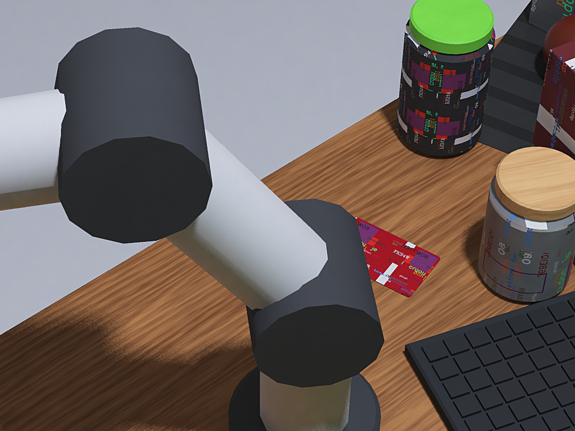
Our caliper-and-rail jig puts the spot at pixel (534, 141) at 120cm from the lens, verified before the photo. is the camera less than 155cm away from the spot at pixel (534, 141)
Yep
